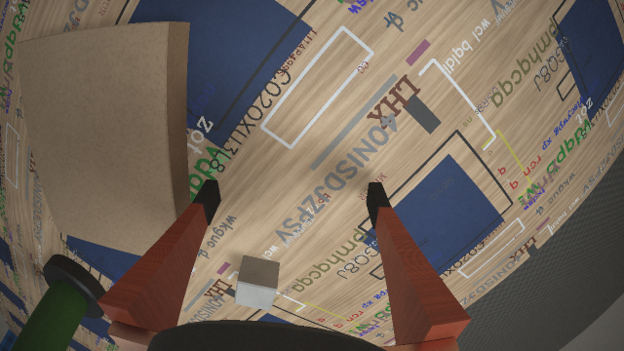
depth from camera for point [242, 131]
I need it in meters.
0.15 m from the camera.
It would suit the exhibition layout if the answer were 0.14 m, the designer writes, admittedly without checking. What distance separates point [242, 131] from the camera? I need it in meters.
Point [242, 131] sits about 0.15 m away.
